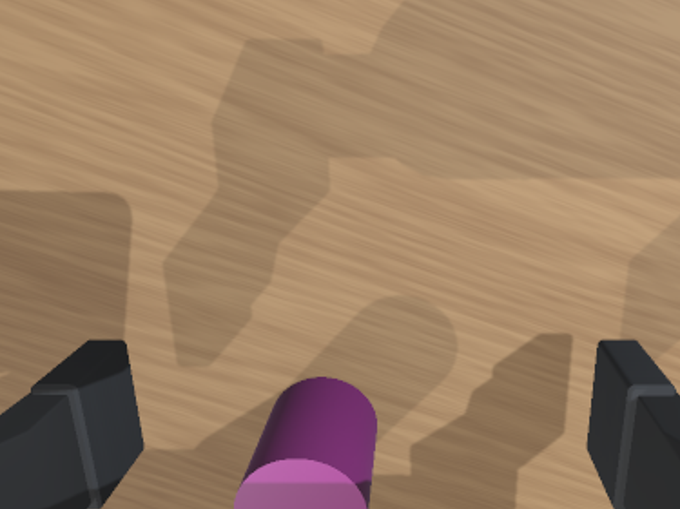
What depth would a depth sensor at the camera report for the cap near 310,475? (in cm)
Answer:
9.8 centimetres
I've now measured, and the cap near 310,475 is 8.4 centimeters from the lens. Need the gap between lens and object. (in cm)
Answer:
8.4 centimetres
